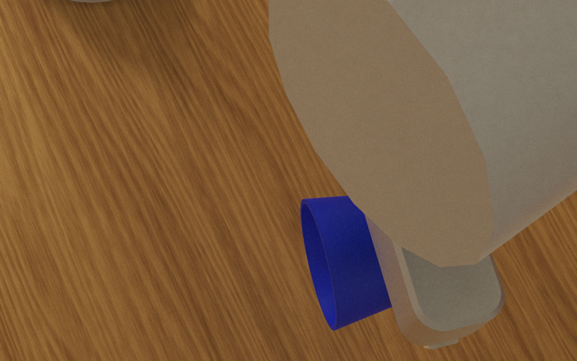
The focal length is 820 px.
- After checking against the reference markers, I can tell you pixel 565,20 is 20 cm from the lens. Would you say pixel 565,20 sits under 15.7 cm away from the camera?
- No
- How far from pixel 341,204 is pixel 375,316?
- 14.3 cm
